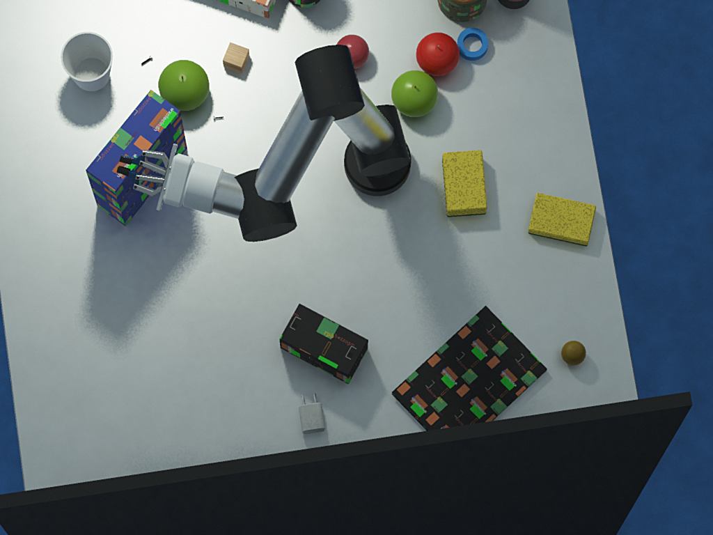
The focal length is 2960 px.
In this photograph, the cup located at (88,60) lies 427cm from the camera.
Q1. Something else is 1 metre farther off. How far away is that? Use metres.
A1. 5.27 metres

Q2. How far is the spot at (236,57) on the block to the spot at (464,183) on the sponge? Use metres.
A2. approx. 0.38 metres

